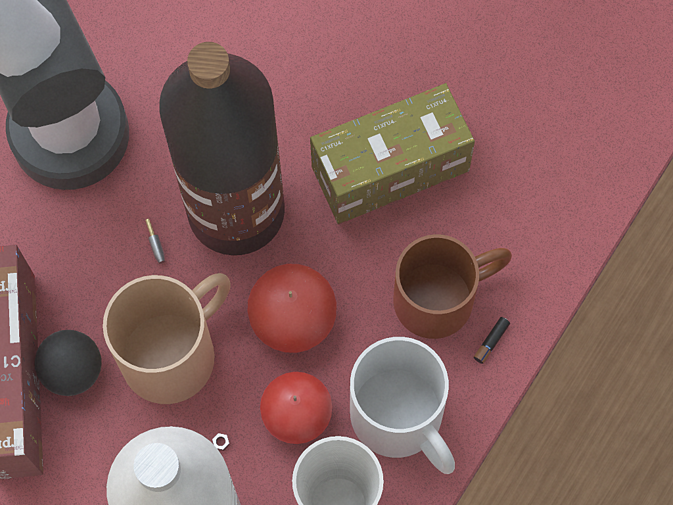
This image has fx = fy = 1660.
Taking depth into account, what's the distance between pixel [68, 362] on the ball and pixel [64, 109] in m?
0.21
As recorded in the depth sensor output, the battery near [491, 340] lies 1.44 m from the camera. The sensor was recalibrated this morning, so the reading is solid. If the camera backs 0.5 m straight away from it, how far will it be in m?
1.94
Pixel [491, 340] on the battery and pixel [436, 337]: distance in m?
0.05
